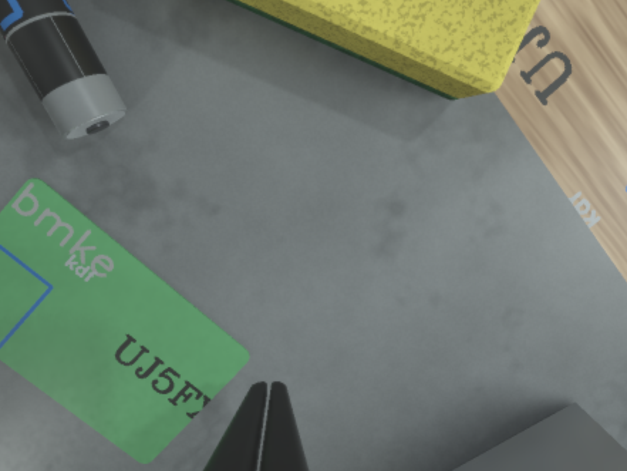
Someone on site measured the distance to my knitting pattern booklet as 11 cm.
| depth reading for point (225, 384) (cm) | 15.5 |
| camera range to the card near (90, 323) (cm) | 14.9 |
